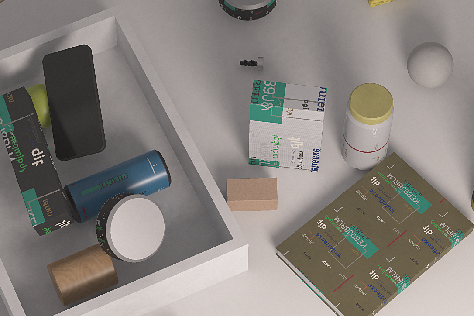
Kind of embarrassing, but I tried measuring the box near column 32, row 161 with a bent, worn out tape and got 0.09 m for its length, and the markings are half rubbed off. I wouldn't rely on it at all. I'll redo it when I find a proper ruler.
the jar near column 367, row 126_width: 0.06 m
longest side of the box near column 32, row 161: 0.2 m
